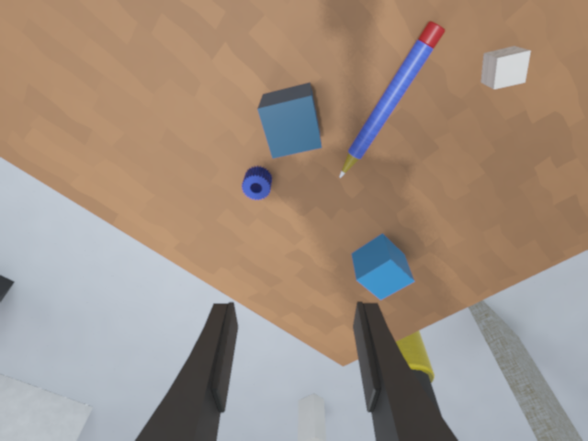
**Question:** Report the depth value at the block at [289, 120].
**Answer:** In camera coordinates, the block at [289, 120] has a depth of 25.1 centimetres.

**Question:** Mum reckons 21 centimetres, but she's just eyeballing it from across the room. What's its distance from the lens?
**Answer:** The scene depth at the block at [289, 120] is 25.1 centimetres.

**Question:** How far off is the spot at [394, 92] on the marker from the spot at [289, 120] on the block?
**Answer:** The vector from the spot at [289, 120] on the block to the spot at [394, 92] on the marker has a length of 9.1 centimetres.

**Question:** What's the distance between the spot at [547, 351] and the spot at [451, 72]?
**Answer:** The straight-line distance between the spot at [547, 351] and the spot at [451, 72] is 242.5 centimetres.

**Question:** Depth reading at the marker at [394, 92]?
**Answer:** Seen from the camera, the marker at [394, 92] lies at a depth of 26.4 centimetres.

